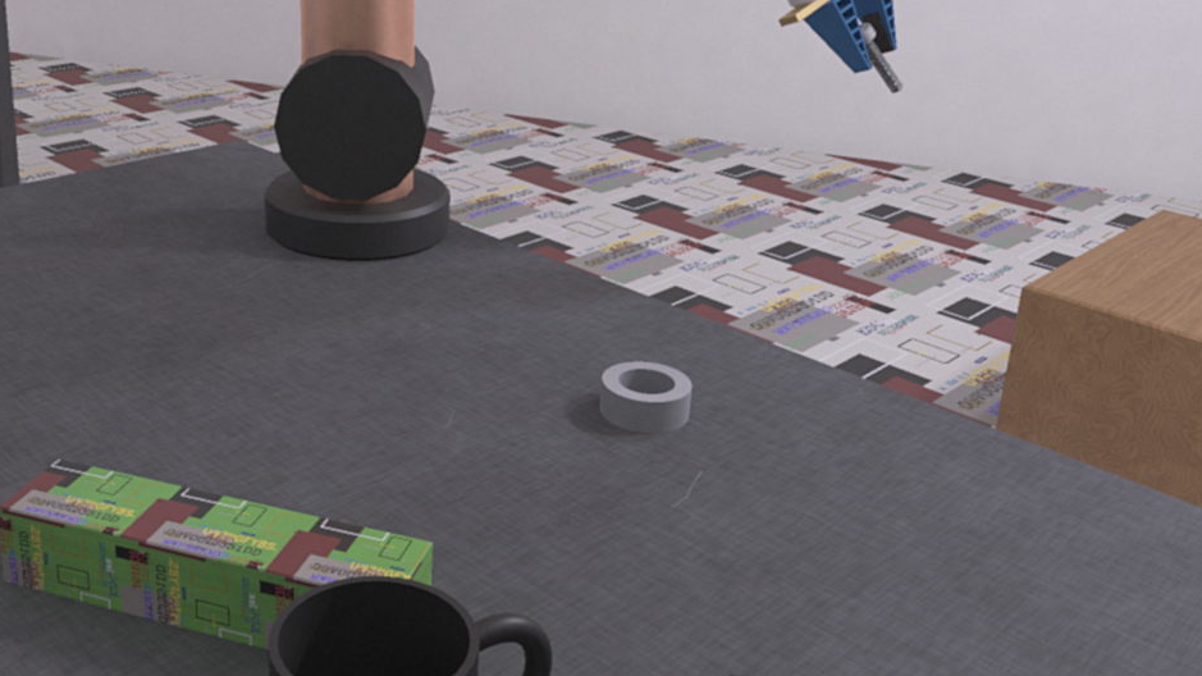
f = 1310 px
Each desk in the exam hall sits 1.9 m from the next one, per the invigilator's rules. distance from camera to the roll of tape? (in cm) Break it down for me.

Actual size ≈ 4.9 cm
Edge pixels: (601, 397), (690, 397)
Size in the image = 690 - 601 = 89 px
Distance = focal length × actual size / size in the image = 1310 × 4.9 / 89 = 72.1 cm
